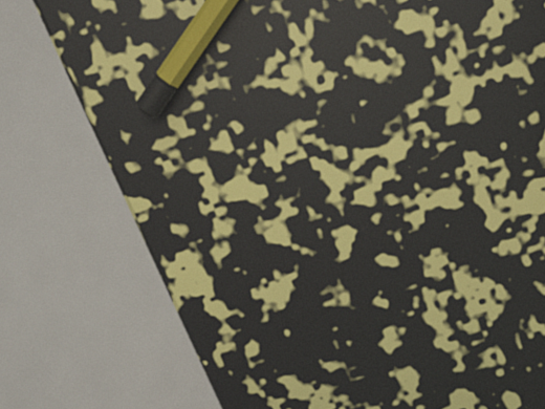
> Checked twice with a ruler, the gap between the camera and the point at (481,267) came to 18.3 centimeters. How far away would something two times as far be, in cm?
36.6 centimeters
